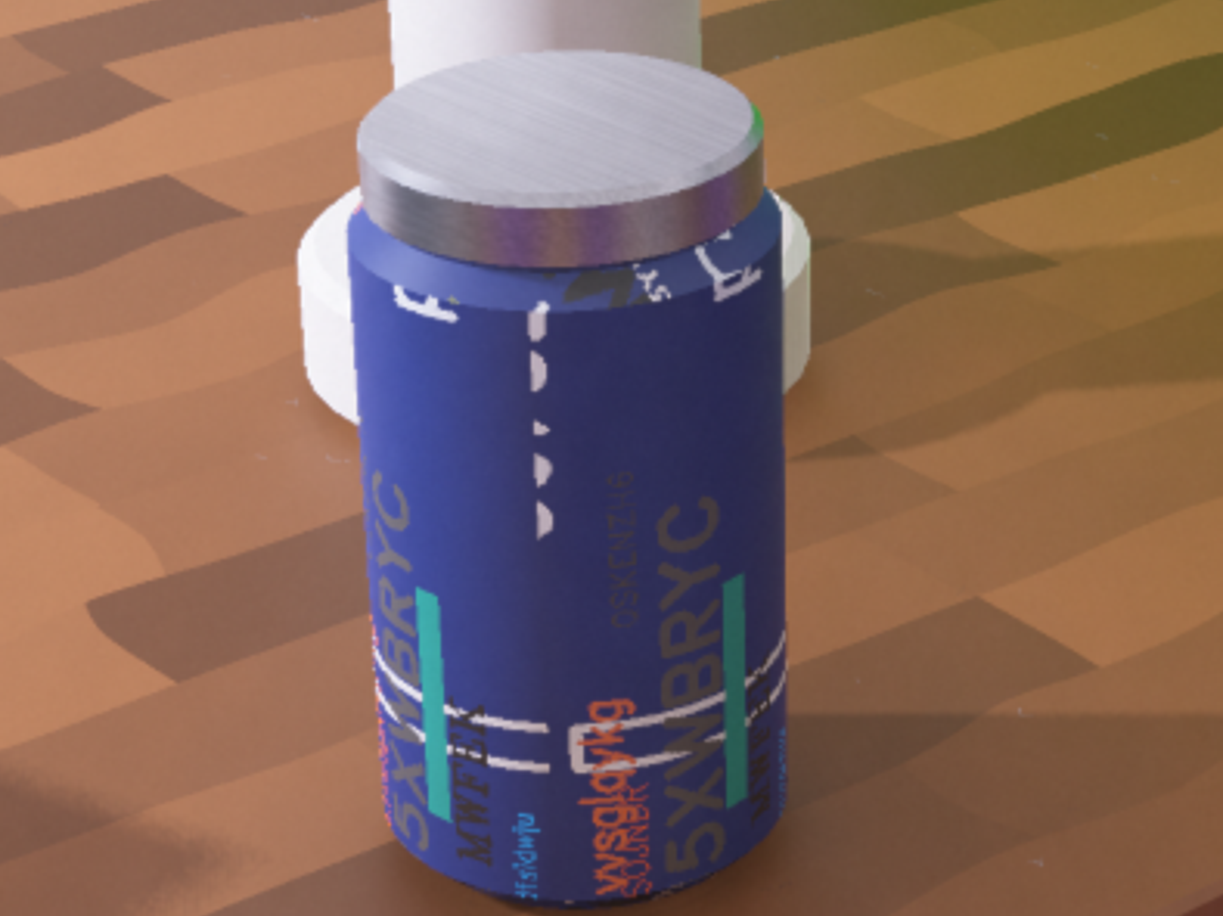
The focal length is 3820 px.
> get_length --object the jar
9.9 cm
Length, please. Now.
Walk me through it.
Physical span ~ 9.9 cm (from the question)
Answer: 9.9 cm
